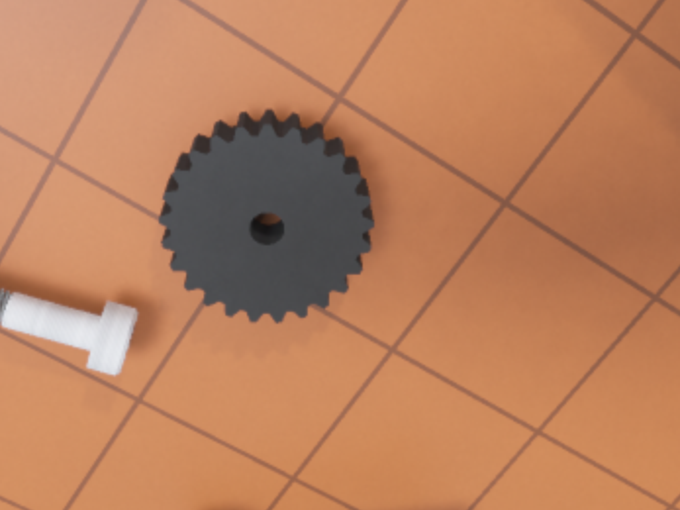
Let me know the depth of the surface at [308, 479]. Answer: about 0.23 m
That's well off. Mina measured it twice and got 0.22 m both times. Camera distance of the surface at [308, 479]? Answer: 0.22 m
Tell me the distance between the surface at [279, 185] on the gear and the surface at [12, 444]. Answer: about 0.09 m
